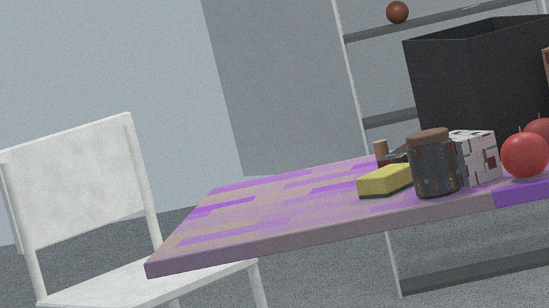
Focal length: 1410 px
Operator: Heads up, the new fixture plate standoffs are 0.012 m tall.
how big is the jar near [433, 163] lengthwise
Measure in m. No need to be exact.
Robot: 0.1 m
